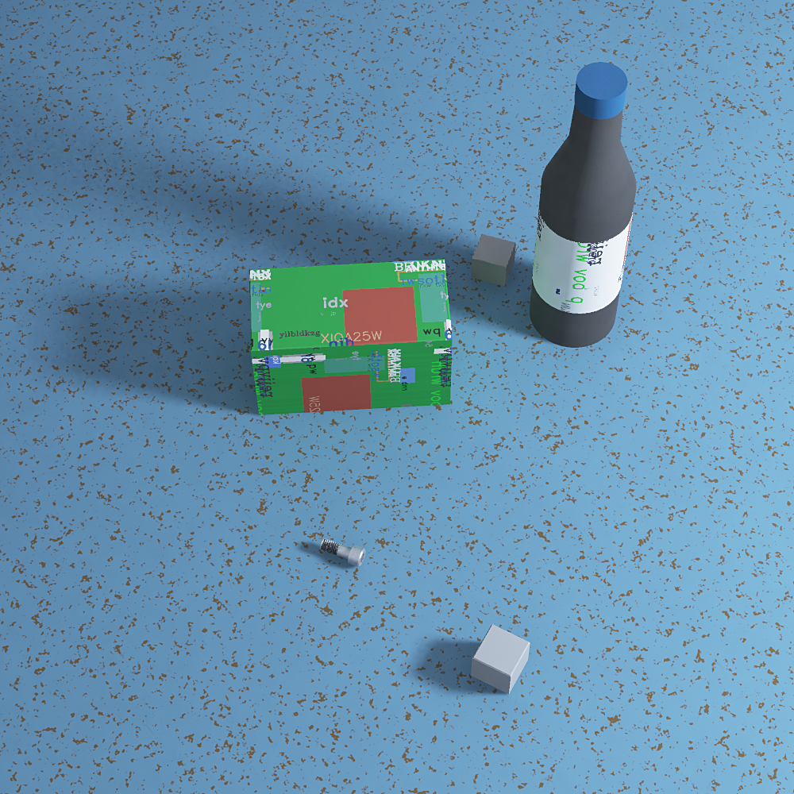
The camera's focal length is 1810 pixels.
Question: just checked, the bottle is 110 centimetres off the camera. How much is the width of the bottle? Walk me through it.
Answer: Depth ≈ 110.0 cm (given)
Endpoints: (540, 197), (632, 212)
Span in pixels = √((632 - 540)² + (212 - 197)²) = 93 px
True span = depth × span in pixels / focal length = 110.0 × 93 / 1810 = 5.7 cm
